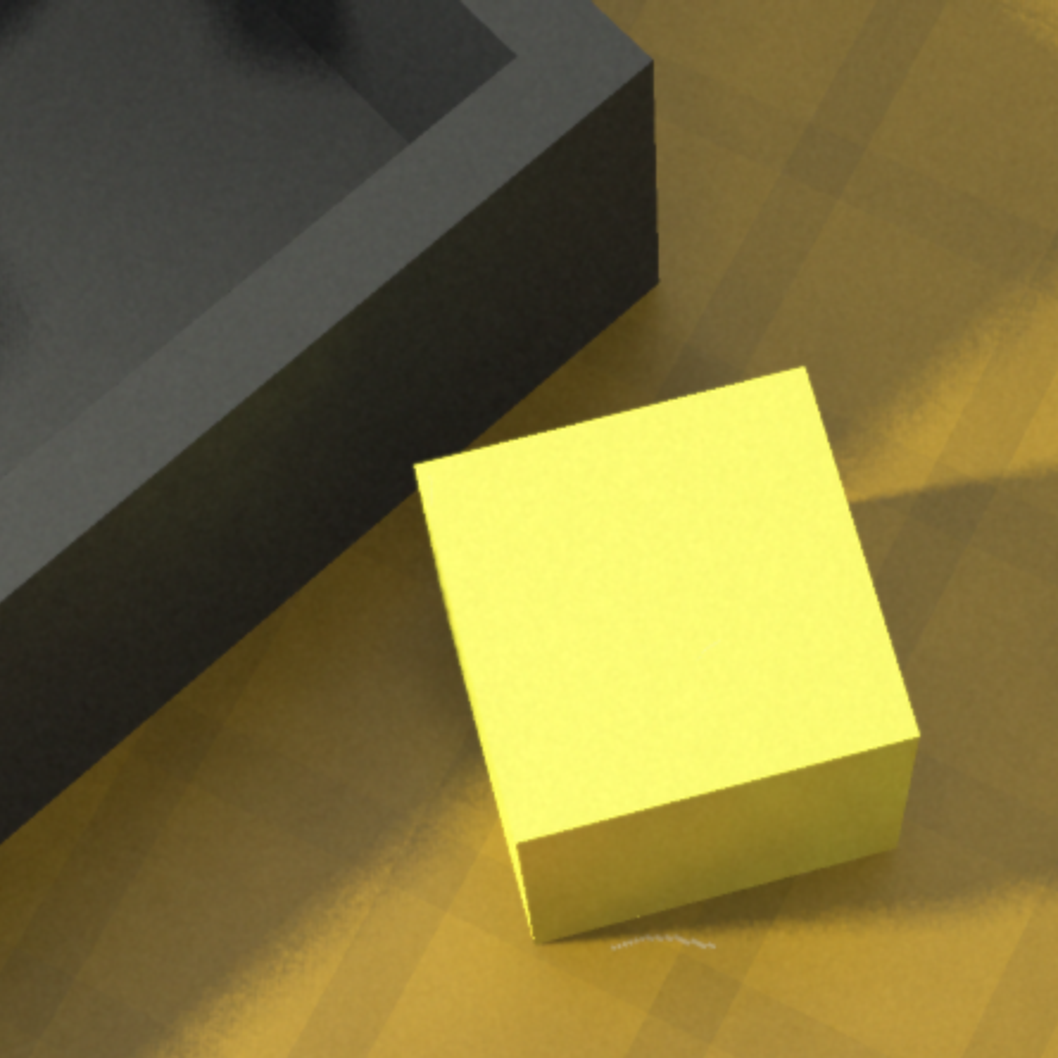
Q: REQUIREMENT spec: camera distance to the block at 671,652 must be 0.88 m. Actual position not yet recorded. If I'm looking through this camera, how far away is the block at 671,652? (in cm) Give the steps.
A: Actual size ≈ 5.8 cm
Opposite edges: (471, 706), (875, 599)
Size in pixels = √((875 - 471)² + (706 - 599)²) = 418 px
Focal length ≈ 3370 px
Distance from the camera = focal length · actual size / size in pixels = 3370 · 5.8 / 418 = 46.8 cm
